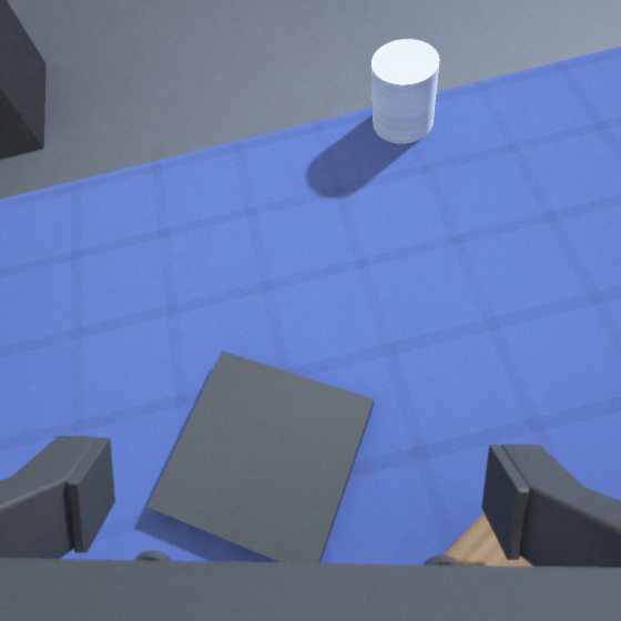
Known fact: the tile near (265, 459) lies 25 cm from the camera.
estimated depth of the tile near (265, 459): 25 cm.
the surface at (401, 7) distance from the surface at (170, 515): 214 cm.
